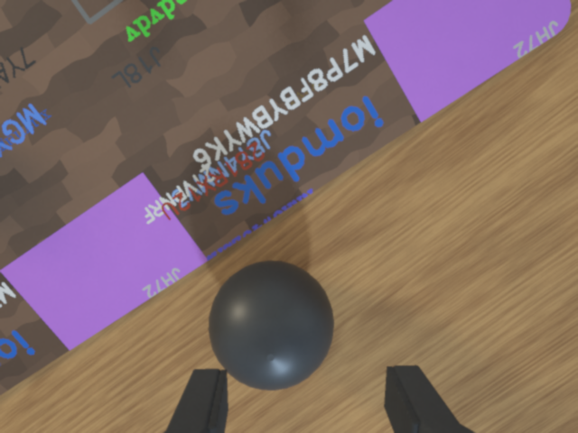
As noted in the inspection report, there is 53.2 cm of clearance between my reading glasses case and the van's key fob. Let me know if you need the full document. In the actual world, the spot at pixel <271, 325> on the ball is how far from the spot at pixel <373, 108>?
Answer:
Around 11.3 cm
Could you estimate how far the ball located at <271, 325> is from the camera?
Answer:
Around 16 cm
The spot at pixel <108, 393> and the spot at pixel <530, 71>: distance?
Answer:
Around 28 cm
